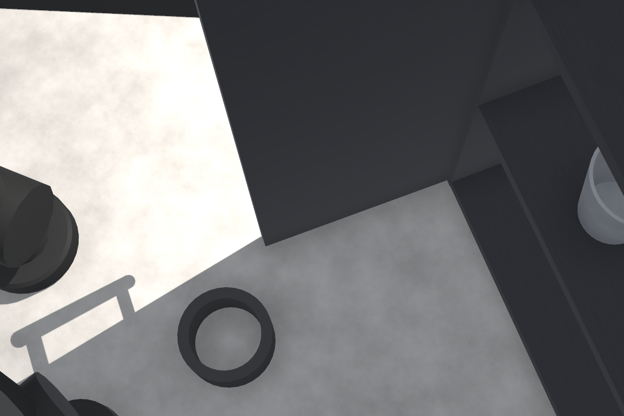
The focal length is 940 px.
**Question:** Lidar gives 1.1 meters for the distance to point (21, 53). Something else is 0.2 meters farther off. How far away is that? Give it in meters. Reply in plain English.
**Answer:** It works out to 1.3 meters.

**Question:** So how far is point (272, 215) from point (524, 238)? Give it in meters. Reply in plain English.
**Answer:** Taking depth into account, point (272, 215) and point (524, 238) are 0.277 meters apart.

